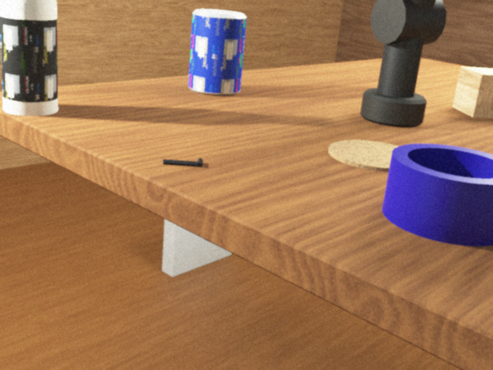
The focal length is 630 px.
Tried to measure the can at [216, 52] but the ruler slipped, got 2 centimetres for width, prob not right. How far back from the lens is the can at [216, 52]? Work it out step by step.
Actual span ≈ 7.2 cm
Edge pixels: (190, 51), (243, 55)
Span in the image = √((243 − 190)² + (55 − 51)²) = 53 px
Depth = focal length × actual span / span in the image = 630 × 7.2 / 53 = 85.6 cm
